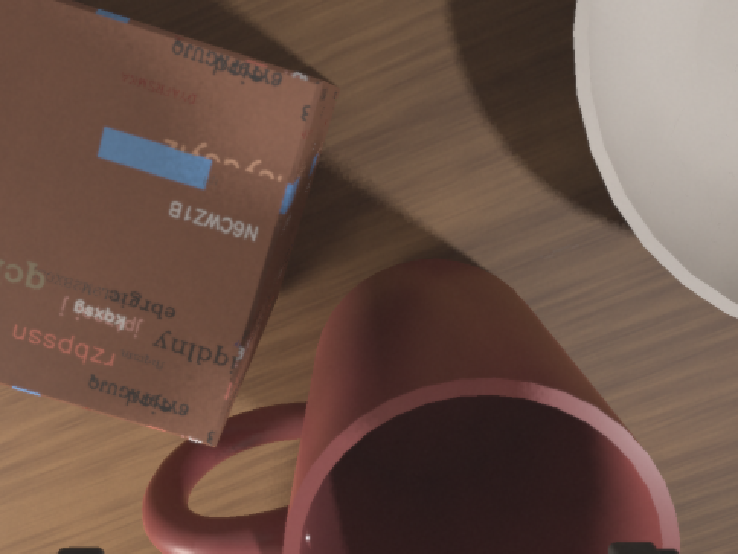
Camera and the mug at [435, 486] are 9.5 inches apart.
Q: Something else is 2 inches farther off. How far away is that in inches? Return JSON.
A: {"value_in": 11.5}
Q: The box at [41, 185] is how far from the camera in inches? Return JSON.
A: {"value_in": 4.9}
